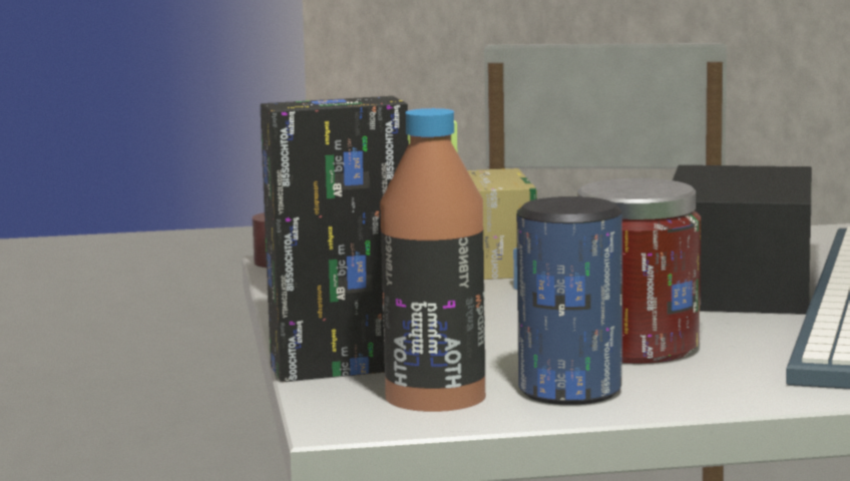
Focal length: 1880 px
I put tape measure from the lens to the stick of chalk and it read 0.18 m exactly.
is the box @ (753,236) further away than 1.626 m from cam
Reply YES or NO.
NO.

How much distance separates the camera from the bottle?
~1.152 m.

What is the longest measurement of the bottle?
~0.188 m.

